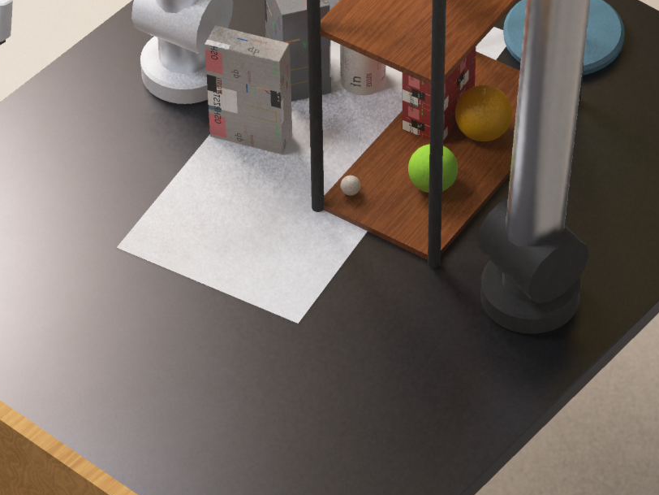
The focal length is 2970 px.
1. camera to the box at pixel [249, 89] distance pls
~3.86 metres
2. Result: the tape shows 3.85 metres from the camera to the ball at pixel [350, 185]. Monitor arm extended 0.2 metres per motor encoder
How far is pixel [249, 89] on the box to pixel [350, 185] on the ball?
~0.18 metres
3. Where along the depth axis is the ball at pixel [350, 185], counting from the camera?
3.85 metres
